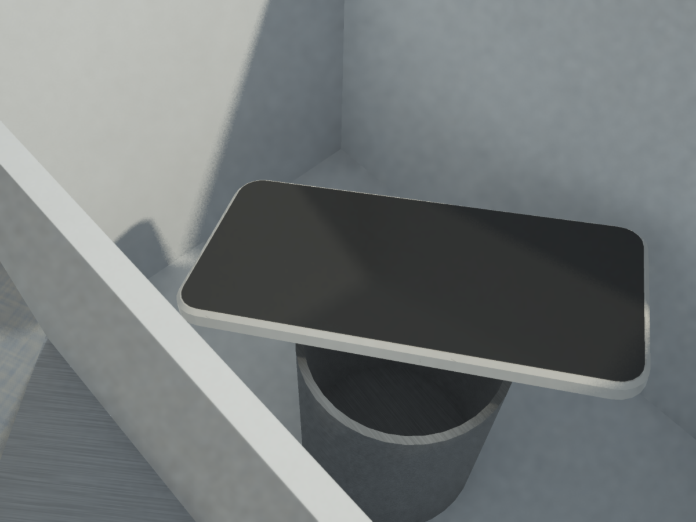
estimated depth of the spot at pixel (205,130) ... 0.361 m
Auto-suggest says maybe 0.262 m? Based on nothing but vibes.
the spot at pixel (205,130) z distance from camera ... 0.361 m
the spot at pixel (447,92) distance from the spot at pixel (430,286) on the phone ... 0.121 m
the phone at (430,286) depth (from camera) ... 0.269 m
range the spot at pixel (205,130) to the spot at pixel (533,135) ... 0.149 m
